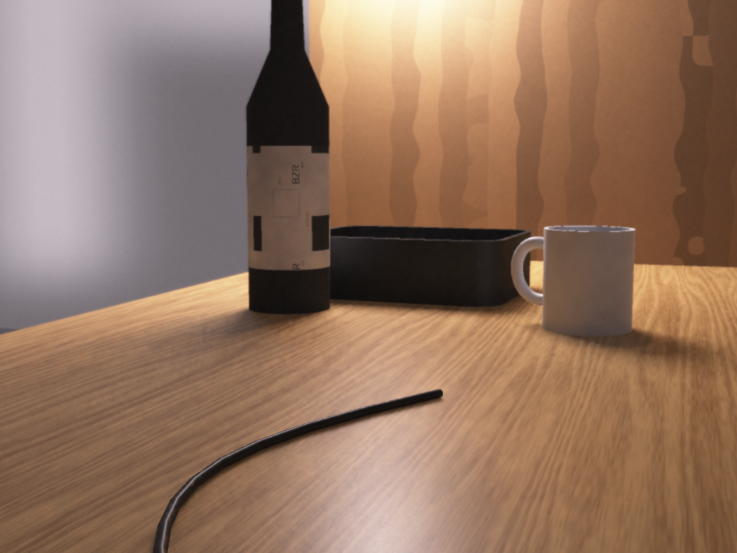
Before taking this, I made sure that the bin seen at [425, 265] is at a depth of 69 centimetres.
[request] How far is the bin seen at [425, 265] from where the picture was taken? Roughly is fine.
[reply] Seen from the camera, the bin seen at [425, 265] lies at a depth of 69 centimetres.
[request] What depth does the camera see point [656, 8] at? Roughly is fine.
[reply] In camera coordinates, point [656, 8] has a depth of 94 centimetres.
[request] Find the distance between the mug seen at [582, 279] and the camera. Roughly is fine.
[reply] Relative to the camera, the mug seen at [582, 279] sits at a depth of 56 centimetres.
